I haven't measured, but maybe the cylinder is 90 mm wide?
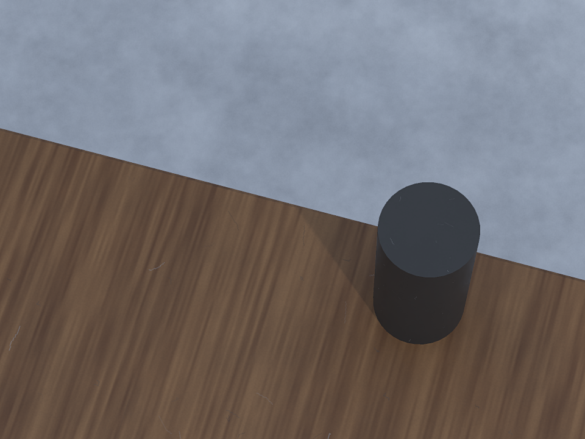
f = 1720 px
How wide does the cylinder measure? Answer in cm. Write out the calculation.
Distance: about 70.6 cm
Edges: (376, 253), (472, 272)
Size in the image = sqrt((472 - 376)^2 + (272 - 253)^2) = 98 px
True size = distance * size in the image / focal length = 70.6 * 98 / 1720 = 4.0 cm
